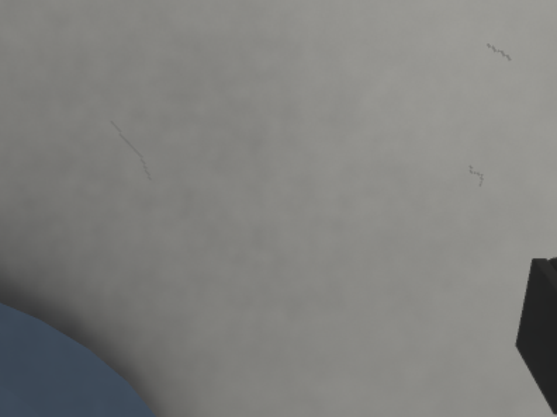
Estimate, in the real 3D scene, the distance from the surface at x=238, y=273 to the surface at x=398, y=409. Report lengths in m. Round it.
0.1 m
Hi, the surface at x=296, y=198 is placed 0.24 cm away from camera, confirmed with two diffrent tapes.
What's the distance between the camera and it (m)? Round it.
I think there's been a mix-up: it looks like 0.24 m, not 0.24 cm.
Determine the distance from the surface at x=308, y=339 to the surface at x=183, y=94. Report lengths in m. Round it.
0.11 m
